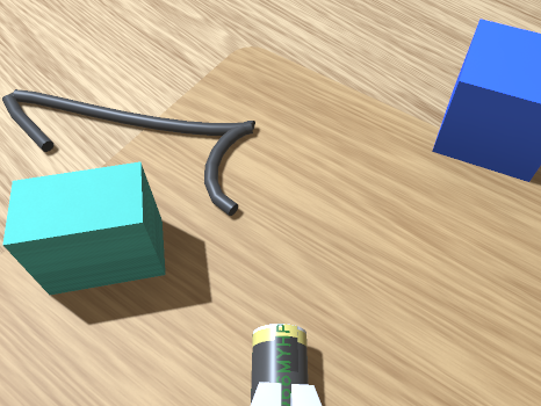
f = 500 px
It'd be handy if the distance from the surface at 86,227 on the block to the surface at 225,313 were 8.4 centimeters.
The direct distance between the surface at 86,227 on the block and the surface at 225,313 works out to 6.8 centimeters.
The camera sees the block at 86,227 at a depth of 18.5 centimeters.
